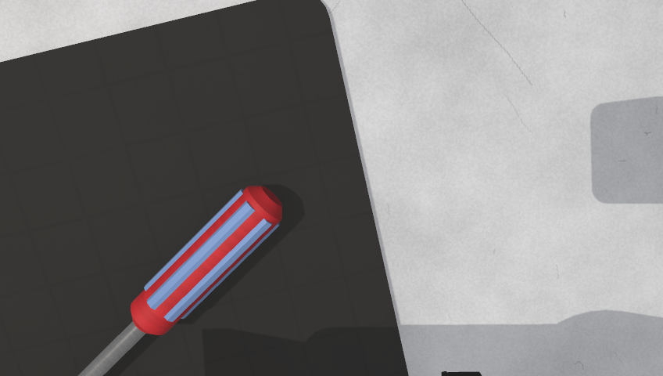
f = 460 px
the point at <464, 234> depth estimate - 155 millimeters
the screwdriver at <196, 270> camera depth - 137 millimeters
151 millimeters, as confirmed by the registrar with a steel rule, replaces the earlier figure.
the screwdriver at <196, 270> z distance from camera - 151 millimeters
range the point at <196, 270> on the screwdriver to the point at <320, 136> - 61 millimeters
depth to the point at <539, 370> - 179 millimeters
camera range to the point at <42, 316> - 171 millimeters
